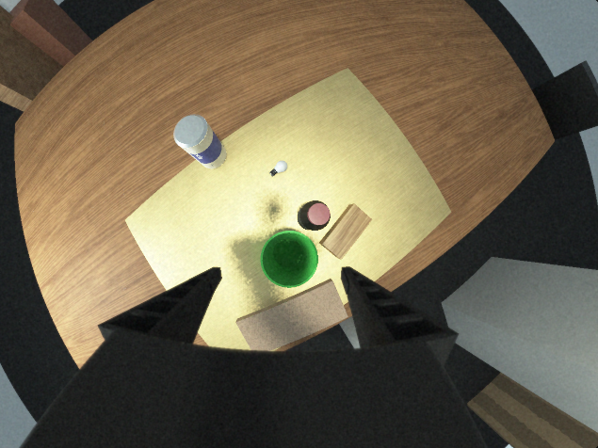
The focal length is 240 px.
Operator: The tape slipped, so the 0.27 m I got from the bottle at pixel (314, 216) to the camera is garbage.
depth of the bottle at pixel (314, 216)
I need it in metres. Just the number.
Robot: 0.324
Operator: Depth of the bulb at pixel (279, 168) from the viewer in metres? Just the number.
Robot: 0.413
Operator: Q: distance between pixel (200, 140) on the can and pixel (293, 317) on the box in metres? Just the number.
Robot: 0.331
